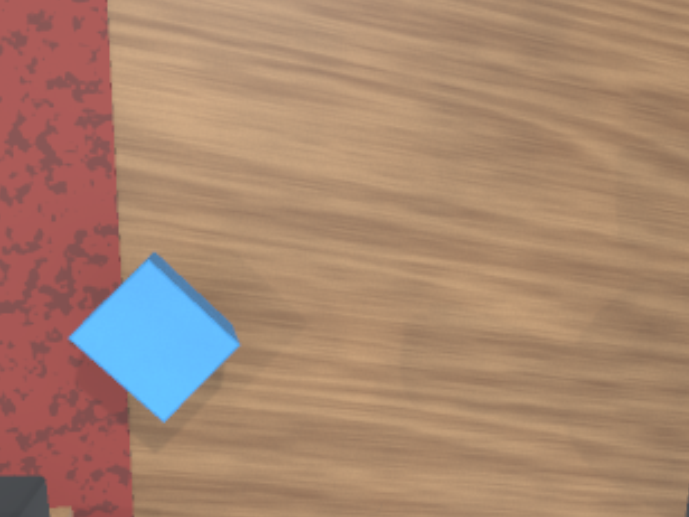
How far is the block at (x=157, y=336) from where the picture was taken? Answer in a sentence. The camera is 0.213 metres from the block at (x=157, y=336).
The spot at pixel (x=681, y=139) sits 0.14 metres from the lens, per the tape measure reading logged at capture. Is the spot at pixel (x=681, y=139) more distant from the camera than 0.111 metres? yes
